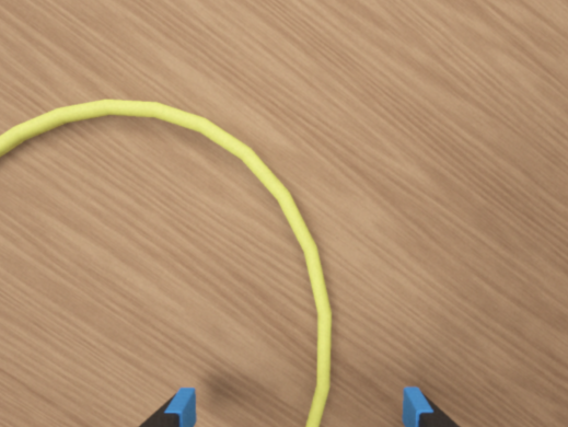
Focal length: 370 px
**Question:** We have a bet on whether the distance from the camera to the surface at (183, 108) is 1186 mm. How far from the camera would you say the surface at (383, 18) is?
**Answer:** about 160 mm

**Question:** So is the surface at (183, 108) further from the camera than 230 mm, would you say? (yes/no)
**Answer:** no

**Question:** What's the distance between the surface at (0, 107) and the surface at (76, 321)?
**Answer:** about 96 mm

